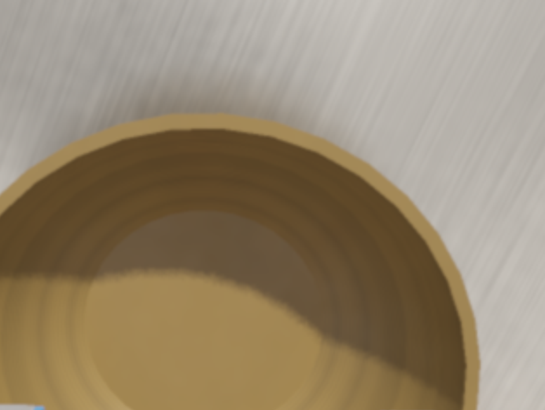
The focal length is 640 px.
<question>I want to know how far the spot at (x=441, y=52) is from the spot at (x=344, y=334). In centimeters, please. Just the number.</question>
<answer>7.6</answer>
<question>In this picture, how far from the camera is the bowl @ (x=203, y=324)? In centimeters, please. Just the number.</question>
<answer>17.1</answer>
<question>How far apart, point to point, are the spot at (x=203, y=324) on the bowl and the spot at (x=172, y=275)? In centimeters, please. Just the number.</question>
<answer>1.6</answer>
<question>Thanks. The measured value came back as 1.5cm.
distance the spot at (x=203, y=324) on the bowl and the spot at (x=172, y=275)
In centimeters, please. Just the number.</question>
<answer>1.5</answer>
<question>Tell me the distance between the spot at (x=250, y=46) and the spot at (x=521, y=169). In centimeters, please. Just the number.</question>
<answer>7.3</answer>
